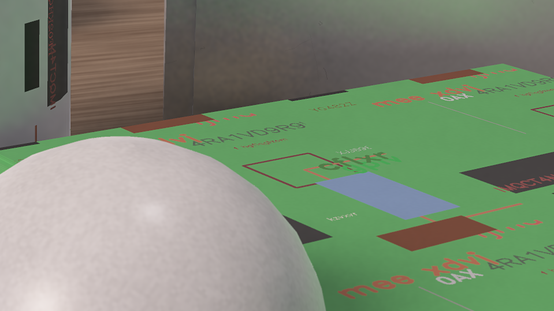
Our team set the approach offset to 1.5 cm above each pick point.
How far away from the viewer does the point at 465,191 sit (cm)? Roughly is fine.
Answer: The depth at the point at 465,191 is 29 cm.
